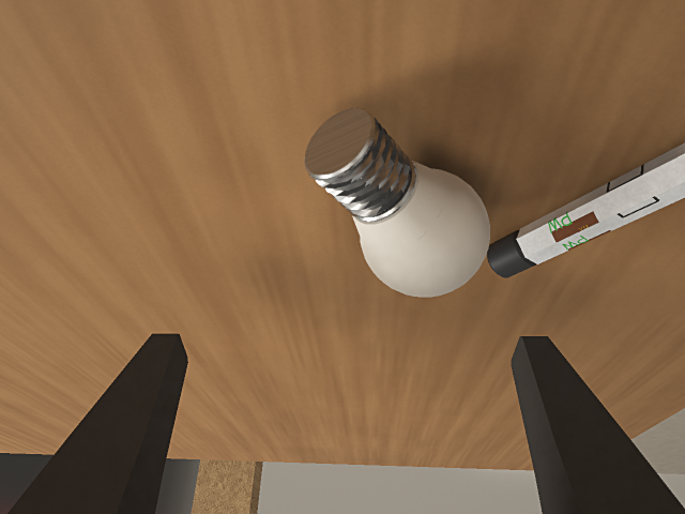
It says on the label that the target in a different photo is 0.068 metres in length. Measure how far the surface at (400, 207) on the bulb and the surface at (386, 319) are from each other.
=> It's about 0.101 metres.
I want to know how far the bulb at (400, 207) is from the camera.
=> It's about 0.108 metres away.
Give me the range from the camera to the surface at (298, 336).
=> Estimated at 0.22 metres.
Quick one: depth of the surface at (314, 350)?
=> The depth is 0.232 metres.
